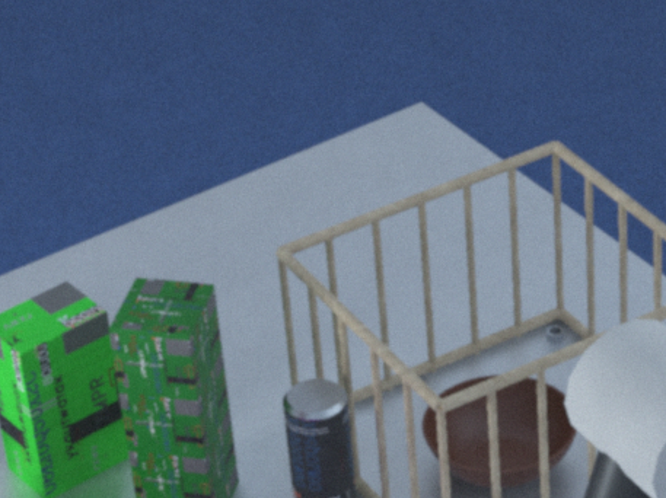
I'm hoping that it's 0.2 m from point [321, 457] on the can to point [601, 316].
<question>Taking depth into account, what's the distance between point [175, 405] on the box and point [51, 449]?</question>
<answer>around 0.16 m</answer>
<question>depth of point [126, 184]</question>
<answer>around 4.3 m</answer>
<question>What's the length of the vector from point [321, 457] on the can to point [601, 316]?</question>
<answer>around 0.4 m</answer>
